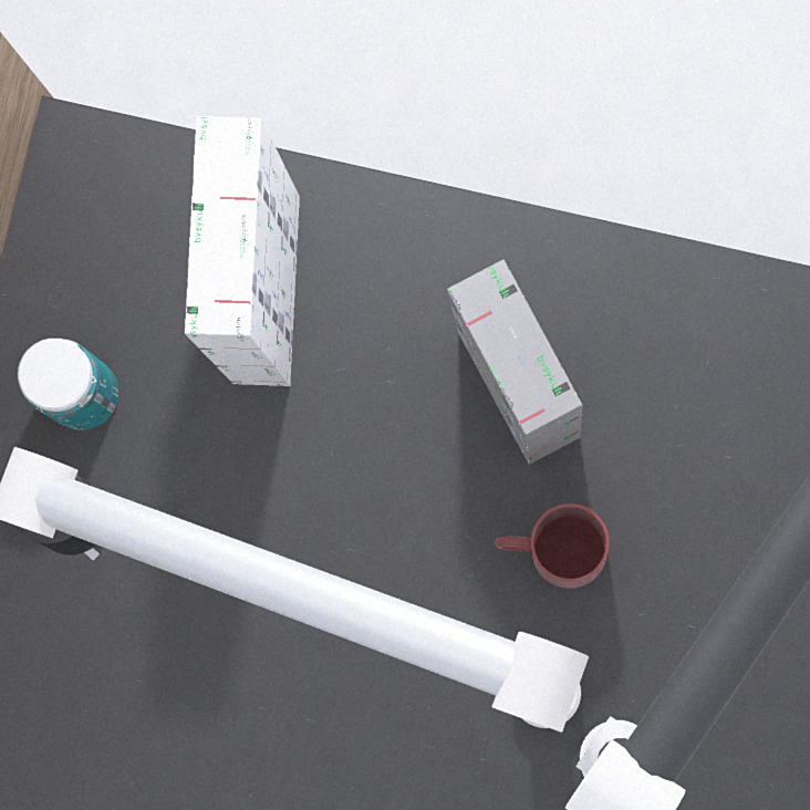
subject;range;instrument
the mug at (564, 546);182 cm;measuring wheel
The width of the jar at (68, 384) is 6 cm.
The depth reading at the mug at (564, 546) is 182 cm.
